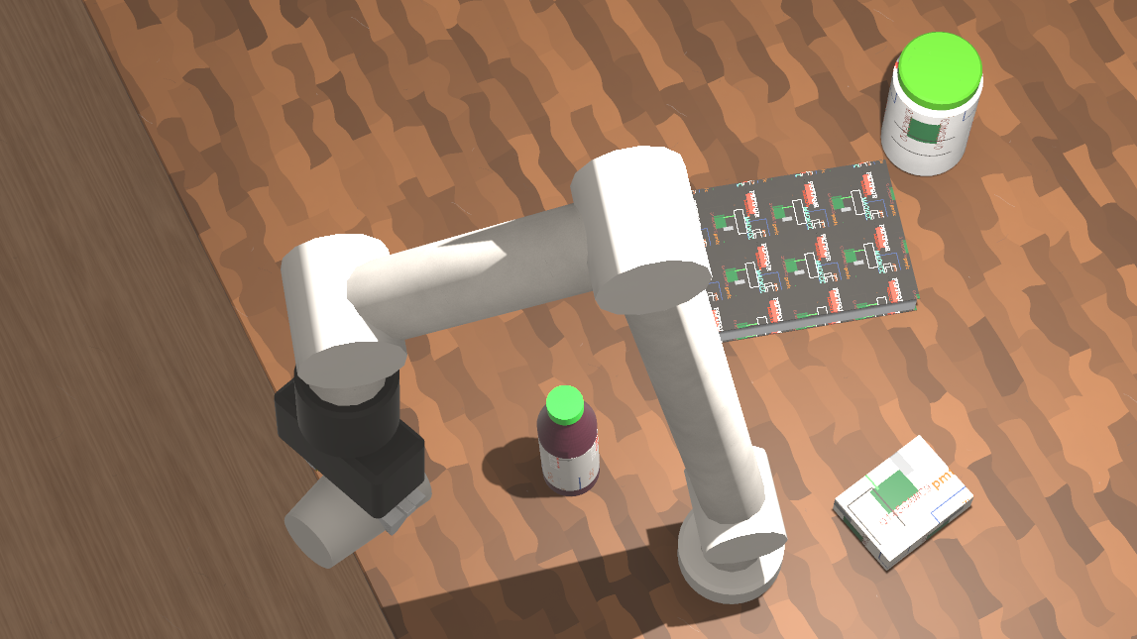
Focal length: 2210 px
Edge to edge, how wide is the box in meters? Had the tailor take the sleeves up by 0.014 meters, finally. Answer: Around 0.1 meters.
